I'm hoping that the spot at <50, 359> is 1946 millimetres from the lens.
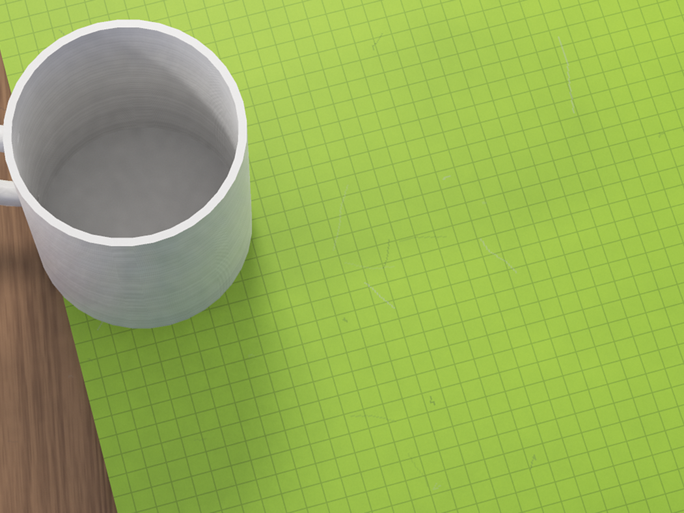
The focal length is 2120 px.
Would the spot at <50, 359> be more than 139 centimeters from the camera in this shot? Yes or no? no
